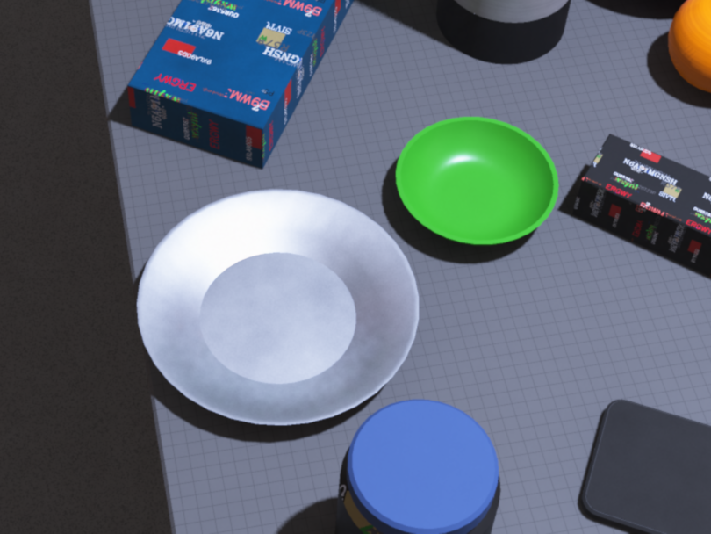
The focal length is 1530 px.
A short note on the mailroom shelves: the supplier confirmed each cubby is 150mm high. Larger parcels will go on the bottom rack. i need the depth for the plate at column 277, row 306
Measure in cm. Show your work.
Actual size ≈ 16.2 cm
Opposite edges: (137, 306), (418, 306)
Apparent size = 418 − 137 = 281 px
Distance = focal length × actual size / apparent size = 1530 × 16.2 / 281 = 88.2 cm
